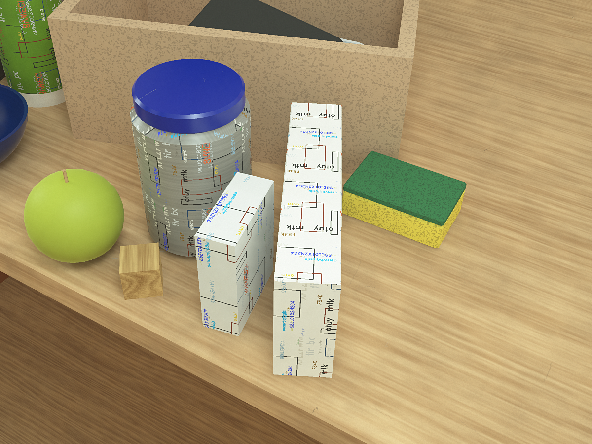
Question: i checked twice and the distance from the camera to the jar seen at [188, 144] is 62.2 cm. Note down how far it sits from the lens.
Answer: 62.2 cm.

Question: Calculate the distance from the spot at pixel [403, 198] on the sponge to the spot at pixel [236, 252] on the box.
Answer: 23.4 cm.

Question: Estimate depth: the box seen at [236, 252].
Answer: 57.9 cm.

